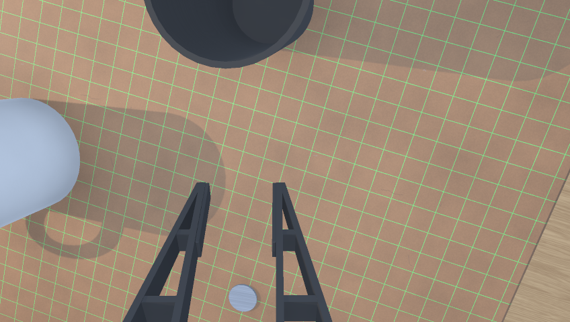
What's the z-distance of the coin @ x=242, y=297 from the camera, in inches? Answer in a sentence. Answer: It's 13.1 inches away.
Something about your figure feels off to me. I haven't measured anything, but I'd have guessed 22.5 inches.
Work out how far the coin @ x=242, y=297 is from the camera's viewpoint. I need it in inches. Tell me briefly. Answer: Close to 13.1 inches.
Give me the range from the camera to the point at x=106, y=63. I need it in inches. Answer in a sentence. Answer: It's about 12.5 inches away.
